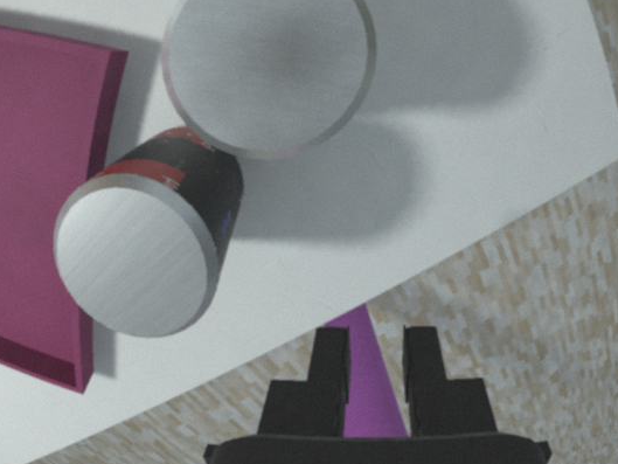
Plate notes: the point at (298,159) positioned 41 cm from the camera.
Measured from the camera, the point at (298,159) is 41 cm away.
